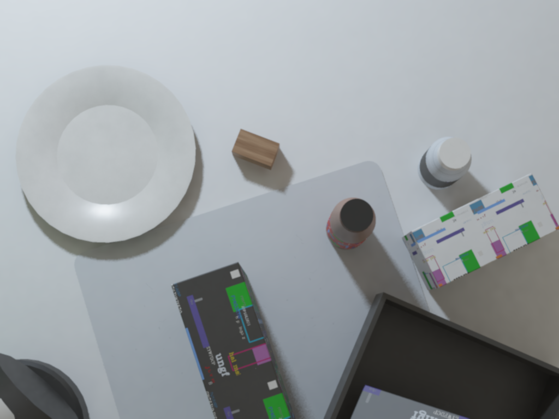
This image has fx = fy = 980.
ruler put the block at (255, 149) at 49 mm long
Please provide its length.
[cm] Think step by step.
Actual span: about 4.9 cm (given)
Answer: 4.9 cm
